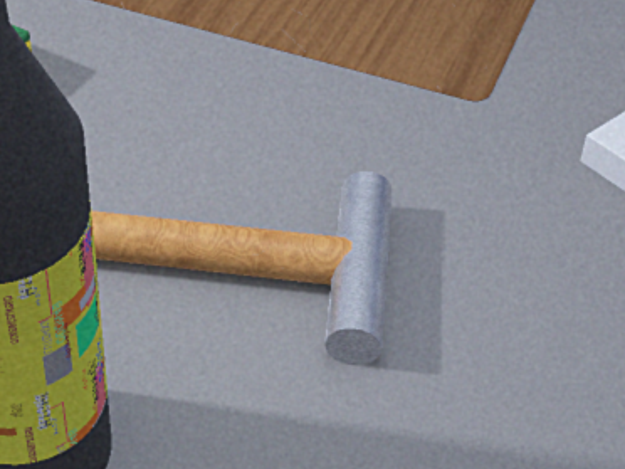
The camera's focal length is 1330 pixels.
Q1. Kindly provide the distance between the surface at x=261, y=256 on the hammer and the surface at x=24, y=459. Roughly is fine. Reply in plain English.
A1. Looks like 7 inches.

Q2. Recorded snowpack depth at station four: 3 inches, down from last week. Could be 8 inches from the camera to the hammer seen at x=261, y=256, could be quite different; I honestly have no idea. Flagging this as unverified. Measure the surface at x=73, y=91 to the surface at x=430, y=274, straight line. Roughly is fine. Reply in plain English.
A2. Around 10 inches.

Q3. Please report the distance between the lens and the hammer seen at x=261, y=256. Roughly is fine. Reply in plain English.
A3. The depth is 27 inches.

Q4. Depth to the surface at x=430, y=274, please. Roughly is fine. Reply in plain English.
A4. Close to 28 inches.

